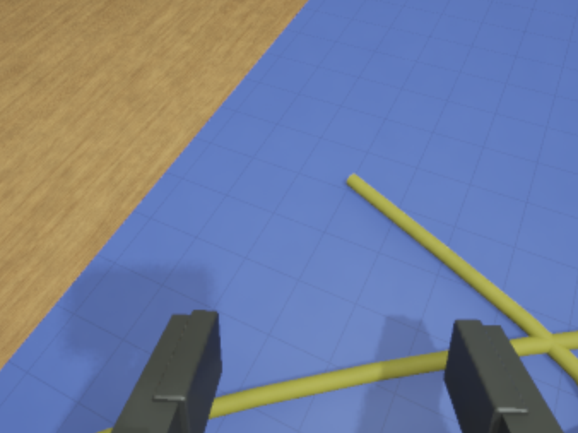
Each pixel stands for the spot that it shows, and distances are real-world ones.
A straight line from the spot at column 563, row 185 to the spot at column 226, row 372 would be 179 mm long.
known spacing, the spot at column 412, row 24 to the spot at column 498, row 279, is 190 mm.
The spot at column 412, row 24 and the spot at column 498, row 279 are 190 mm apart.
